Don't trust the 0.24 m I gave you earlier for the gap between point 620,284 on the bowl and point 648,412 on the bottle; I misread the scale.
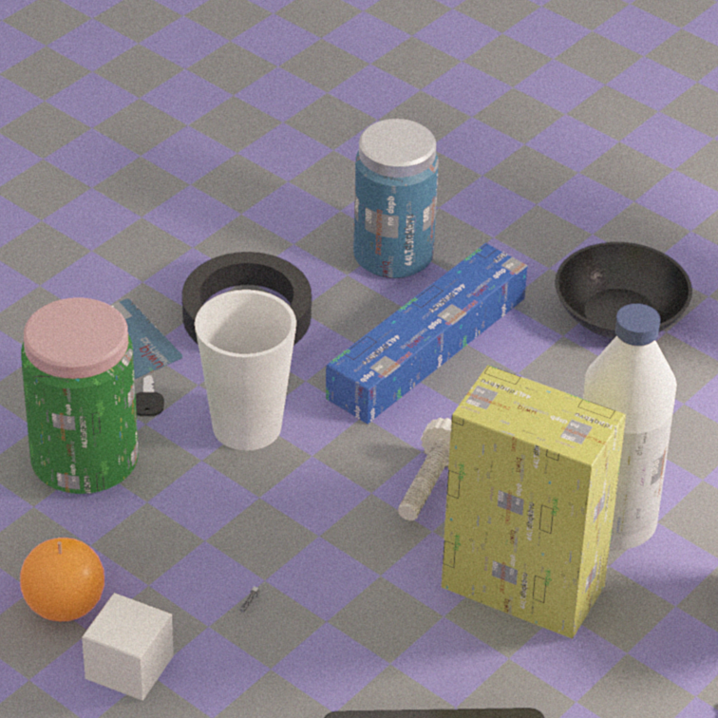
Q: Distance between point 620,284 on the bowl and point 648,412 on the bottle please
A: Approximately 0.32 m.
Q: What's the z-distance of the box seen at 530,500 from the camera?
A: Approximately 1.76 m.
